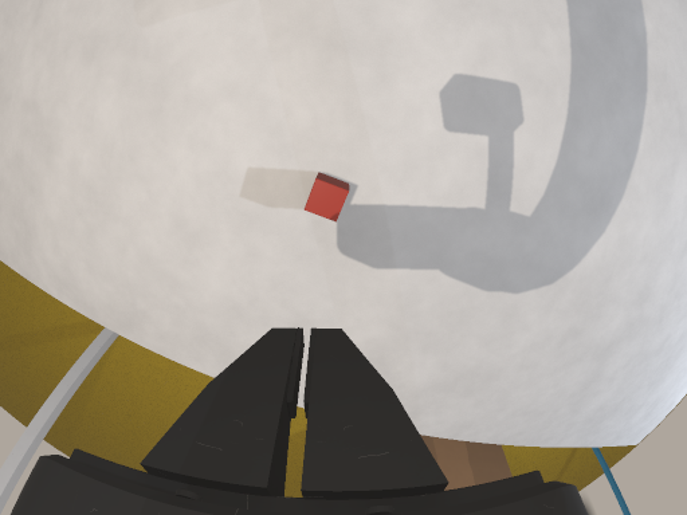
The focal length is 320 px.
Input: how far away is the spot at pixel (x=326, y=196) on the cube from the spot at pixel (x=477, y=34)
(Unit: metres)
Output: approx. 0.17 meters
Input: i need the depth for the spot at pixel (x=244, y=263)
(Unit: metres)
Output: approx. 0.27 meters
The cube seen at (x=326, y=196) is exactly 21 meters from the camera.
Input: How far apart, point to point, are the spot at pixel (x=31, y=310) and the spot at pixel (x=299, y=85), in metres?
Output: approx. 2.398 meters
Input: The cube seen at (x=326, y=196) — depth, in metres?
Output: That 21 meters doesn't fit this picture. I'd estimate 0.219 meters.
